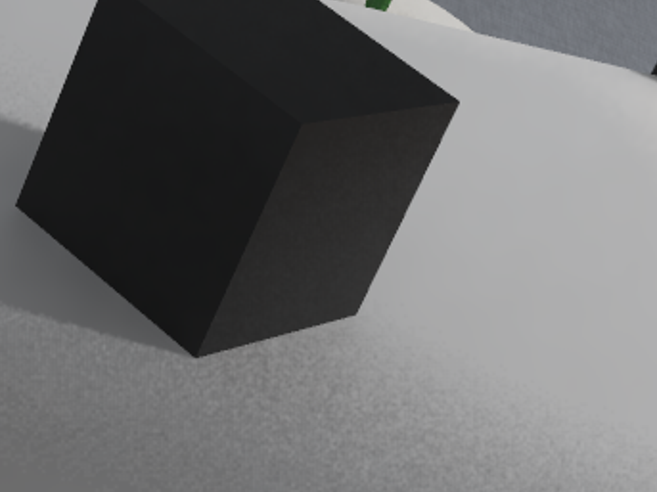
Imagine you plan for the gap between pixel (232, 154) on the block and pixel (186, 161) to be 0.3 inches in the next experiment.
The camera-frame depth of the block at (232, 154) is 14.1 inches.
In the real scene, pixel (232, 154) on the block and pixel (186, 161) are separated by 0.4 inches, point to point.
